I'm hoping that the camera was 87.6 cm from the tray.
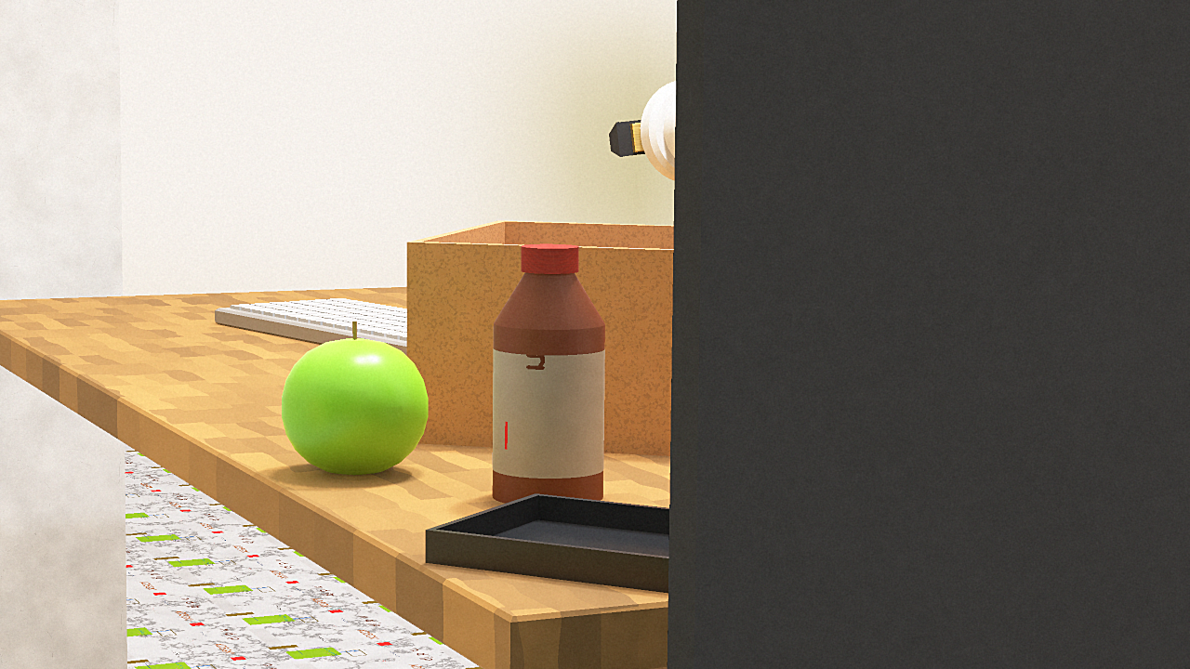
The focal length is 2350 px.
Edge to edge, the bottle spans 5.7 cm.
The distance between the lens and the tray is 113.1 cm.
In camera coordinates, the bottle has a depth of 119.4 cm.
